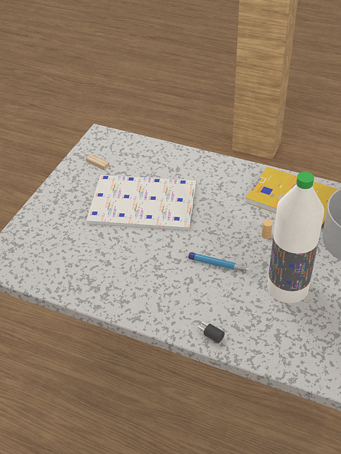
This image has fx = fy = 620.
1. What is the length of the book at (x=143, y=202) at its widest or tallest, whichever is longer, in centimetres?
The true length of the book at (x=143, y=202), not its pixel size, is 24.7cm.
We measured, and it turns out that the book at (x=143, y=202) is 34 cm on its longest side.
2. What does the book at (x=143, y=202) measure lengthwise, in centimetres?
The overall length of the book at (x=143, y=202) works out to 34cm.
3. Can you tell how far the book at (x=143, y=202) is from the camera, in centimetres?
Relative to the camera, the book at (x=143, y=202) sits at a depth of 209.5cm.
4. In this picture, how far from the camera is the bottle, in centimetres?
Along the camera's viewing axis, the bottle is 161.7cm out.
